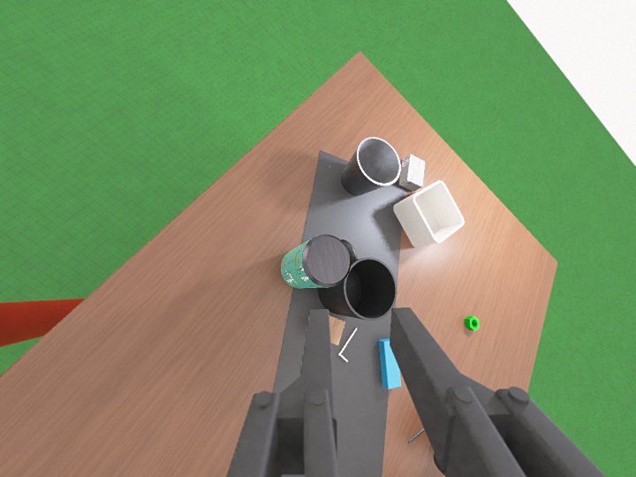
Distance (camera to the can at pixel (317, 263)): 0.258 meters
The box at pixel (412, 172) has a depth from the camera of 0.453 meters.
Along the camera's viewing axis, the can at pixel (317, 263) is 0.258 meters out.
